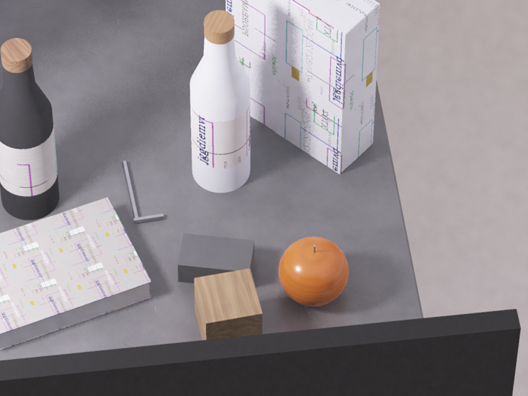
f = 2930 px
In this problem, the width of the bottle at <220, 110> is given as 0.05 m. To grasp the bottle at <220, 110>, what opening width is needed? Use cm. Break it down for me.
Real span ≈ 5.0 cm (from the question)
Answer: 5.0 cm
